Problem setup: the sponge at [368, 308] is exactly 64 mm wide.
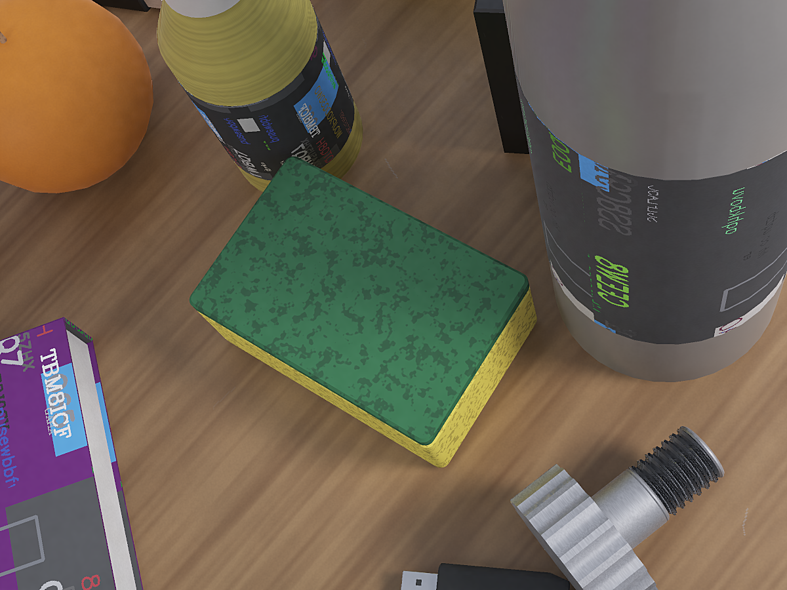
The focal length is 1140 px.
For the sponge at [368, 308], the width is 64 mm.
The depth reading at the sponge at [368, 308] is 349 mm.
